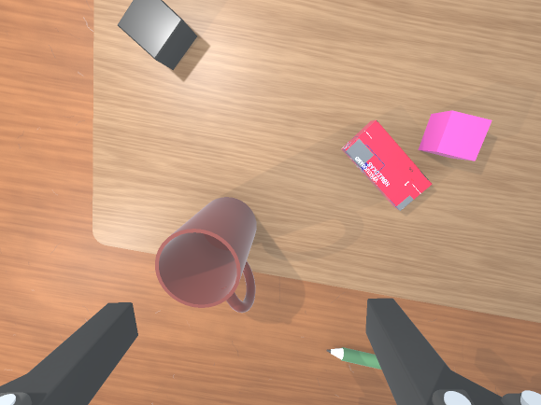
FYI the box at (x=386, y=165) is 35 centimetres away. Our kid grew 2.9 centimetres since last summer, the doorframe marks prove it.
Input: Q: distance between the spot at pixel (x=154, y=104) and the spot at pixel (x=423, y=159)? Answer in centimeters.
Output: 37.1 centimetres
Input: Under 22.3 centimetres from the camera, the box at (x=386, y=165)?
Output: no
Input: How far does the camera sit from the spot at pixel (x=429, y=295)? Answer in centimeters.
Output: 41.7 centimetres
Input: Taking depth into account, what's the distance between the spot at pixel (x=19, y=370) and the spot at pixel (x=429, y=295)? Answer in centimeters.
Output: 71.7 centimetres
